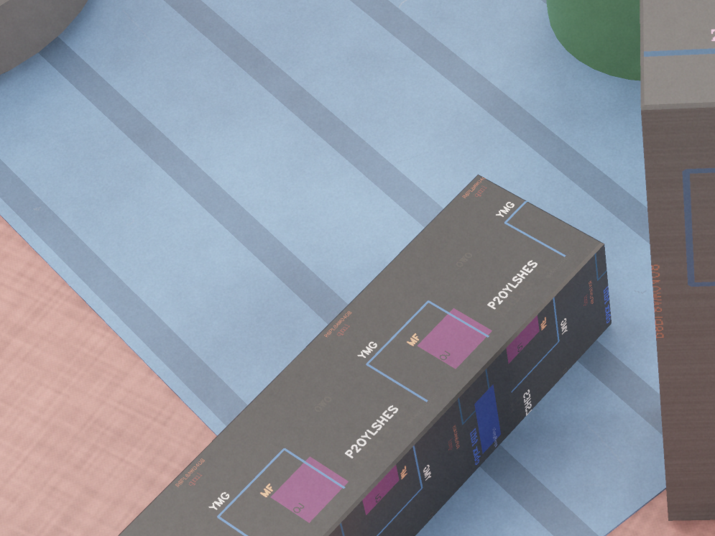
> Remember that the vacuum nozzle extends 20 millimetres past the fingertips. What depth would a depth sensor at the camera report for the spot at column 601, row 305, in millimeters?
711
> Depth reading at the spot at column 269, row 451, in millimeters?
664
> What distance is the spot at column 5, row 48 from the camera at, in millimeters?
809
